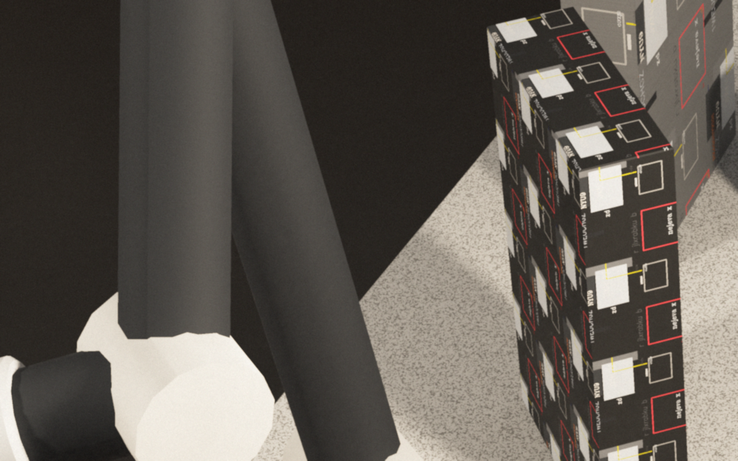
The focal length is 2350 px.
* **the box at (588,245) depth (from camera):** 1326 millimeters.
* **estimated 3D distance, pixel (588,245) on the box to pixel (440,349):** 351 millimeters.
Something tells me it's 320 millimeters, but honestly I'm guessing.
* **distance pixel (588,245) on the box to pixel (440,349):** 351 millimeters.
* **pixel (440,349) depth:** 1661 millimeters.
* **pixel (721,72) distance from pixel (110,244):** 1321 millimeters.
